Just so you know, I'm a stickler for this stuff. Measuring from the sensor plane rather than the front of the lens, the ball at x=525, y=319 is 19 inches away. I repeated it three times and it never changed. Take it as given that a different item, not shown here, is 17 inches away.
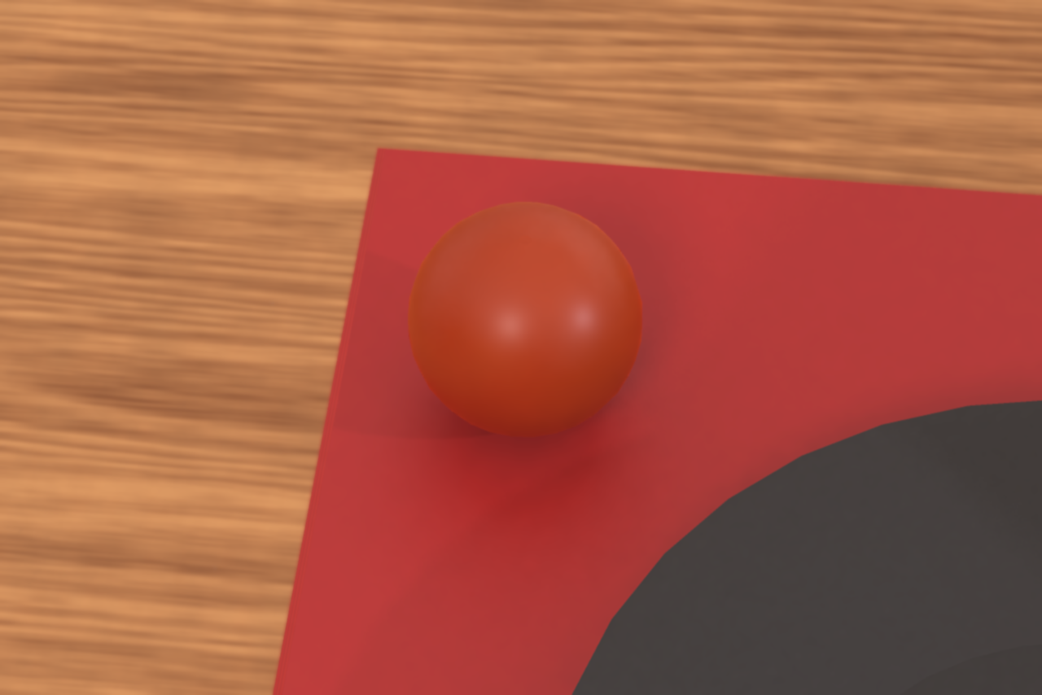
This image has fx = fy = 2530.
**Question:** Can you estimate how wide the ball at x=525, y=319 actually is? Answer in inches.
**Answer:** About 1.8 inches

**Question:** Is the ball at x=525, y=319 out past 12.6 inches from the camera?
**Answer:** Yes

